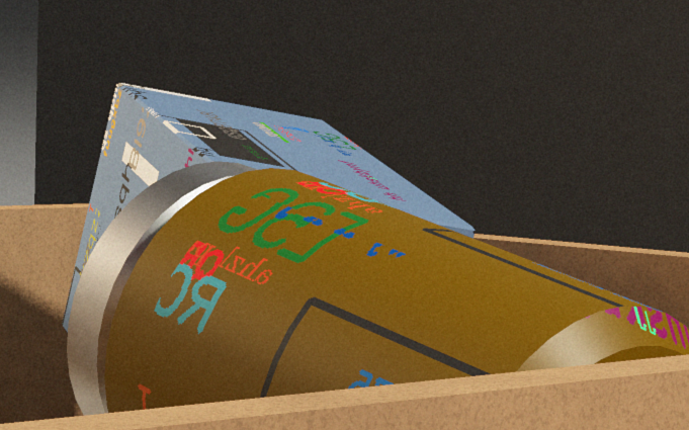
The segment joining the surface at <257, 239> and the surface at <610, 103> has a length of 170.2 inches.
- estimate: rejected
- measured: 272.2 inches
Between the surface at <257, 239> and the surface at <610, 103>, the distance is 272.2 inches.
